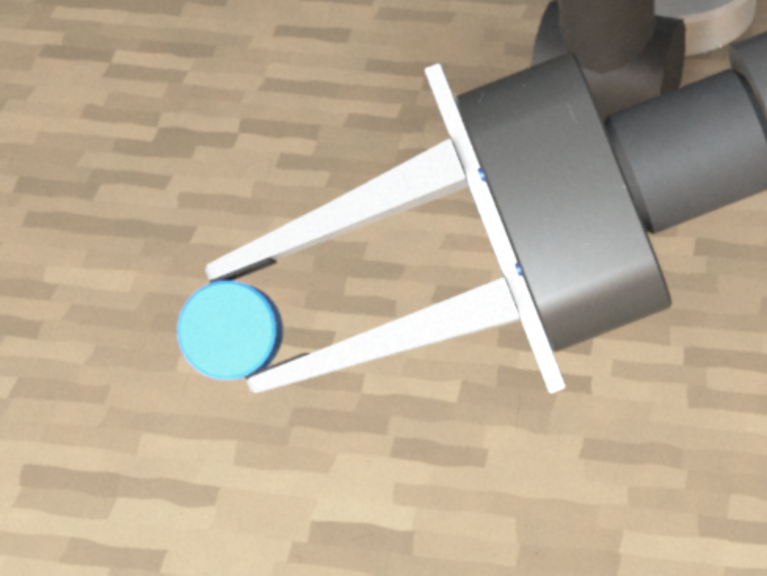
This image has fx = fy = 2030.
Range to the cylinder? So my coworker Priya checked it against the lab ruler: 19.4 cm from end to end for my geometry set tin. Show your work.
True span ≈ 3.5 cm
Endpoints: (178, 330), (283, 330)
Apparent span = 283 − 178 = 105 px
Depth = focal length × true span / apparent span = 2030 × 3.5 / 105 = 67.7 cm
